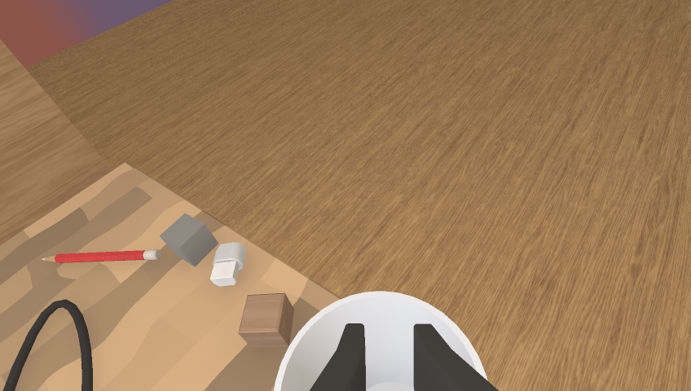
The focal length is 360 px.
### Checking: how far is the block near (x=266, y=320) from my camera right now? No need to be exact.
Roughly 0.24 m.

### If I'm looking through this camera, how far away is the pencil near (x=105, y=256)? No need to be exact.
0.33 m from the camera.

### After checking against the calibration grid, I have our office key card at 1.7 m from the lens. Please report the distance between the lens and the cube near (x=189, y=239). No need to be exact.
Approximately 0.3 m.

